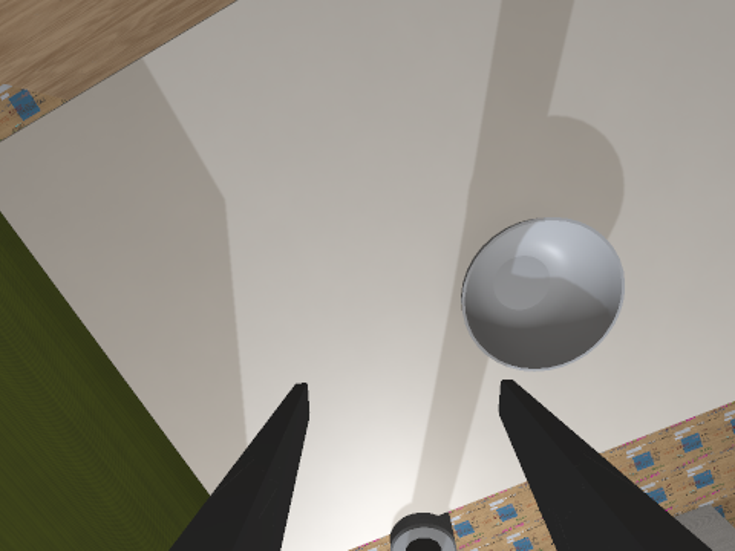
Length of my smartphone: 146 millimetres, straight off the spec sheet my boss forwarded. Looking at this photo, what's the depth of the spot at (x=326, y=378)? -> Depth: 458 millimetres.
